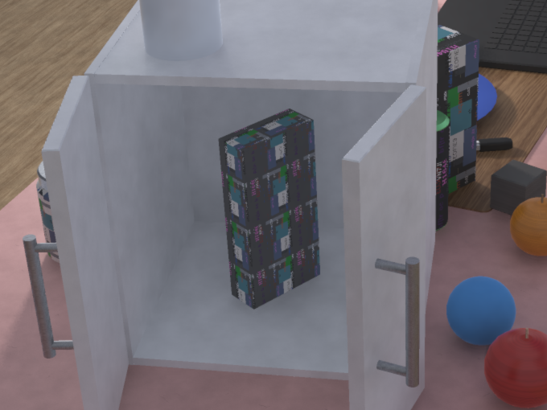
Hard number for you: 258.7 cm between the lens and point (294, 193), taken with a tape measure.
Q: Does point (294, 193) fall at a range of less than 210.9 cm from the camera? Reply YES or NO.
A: NO
